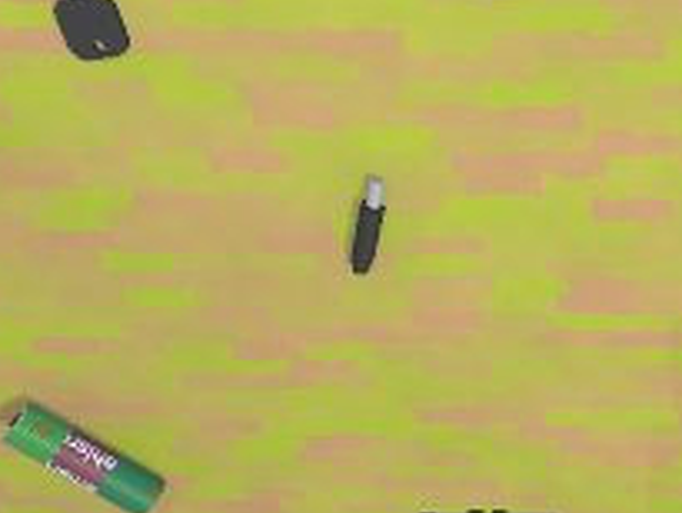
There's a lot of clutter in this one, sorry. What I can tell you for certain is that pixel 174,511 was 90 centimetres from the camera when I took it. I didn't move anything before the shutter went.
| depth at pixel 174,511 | 90 centimetres |
